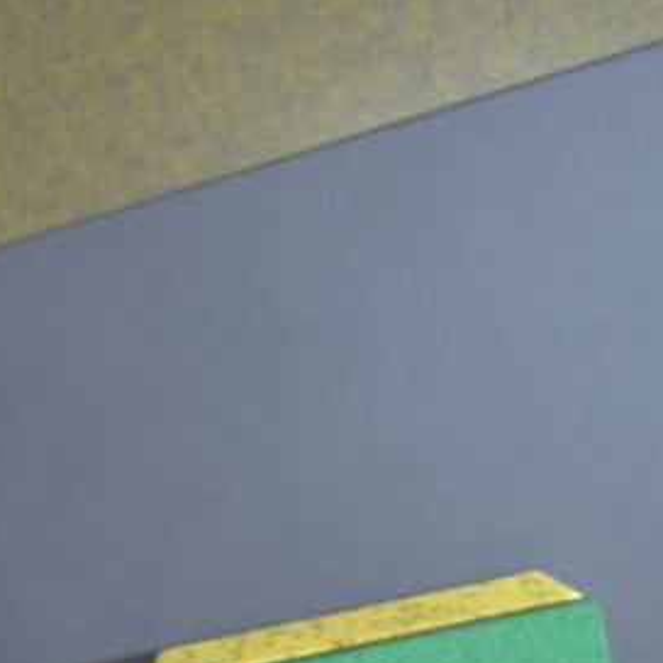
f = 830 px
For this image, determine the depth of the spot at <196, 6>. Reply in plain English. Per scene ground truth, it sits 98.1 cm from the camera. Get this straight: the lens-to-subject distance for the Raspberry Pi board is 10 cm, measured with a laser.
The depth is 98.1 cm.

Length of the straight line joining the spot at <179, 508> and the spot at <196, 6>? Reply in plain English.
I get 89.4 cm.

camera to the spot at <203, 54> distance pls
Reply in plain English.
97.9 cm.

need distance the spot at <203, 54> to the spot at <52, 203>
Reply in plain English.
24 cm

